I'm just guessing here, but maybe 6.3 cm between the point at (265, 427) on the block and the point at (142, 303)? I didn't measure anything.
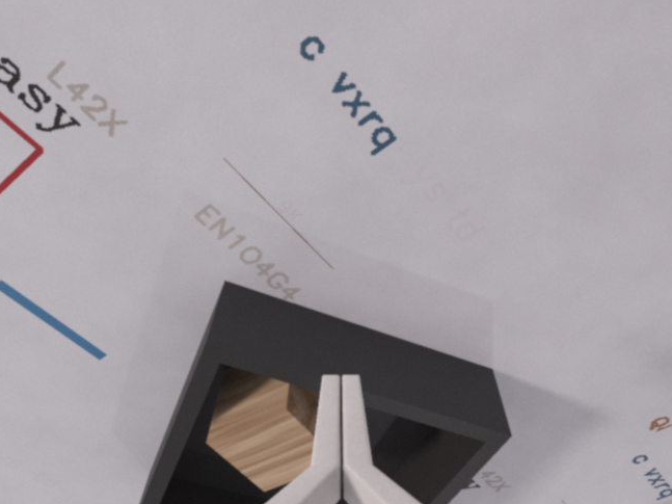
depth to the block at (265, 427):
21.4 cm
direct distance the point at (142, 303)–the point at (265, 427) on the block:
7.3 cm
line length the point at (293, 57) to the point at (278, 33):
0.8 cm
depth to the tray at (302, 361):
20.9 cm
